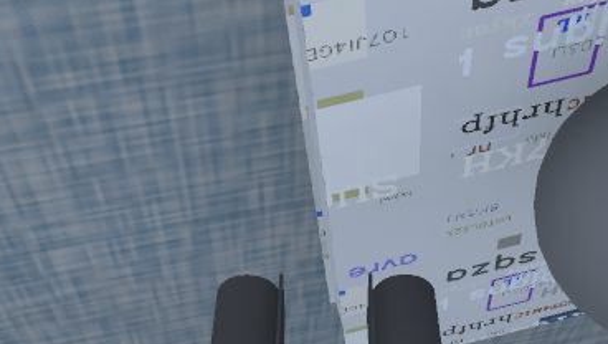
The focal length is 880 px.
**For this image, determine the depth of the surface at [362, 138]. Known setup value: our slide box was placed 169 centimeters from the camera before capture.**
16 centimeters

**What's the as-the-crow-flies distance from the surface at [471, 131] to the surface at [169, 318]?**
11.8 centimeters

